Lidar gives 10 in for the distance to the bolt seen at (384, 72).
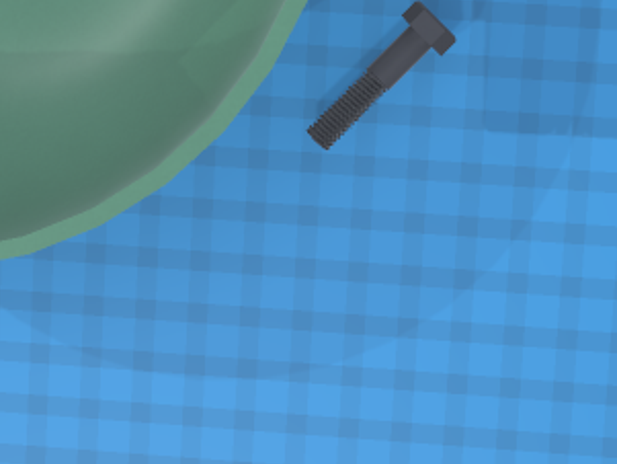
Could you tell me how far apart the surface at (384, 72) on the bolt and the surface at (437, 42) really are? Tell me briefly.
I get 0.6 in.
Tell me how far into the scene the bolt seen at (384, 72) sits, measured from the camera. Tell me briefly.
It's 10 in, as stated.
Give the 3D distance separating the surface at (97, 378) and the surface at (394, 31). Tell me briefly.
Straight line: 4.6 in.
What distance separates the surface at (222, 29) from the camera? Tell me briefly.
It's 9.7 in away.
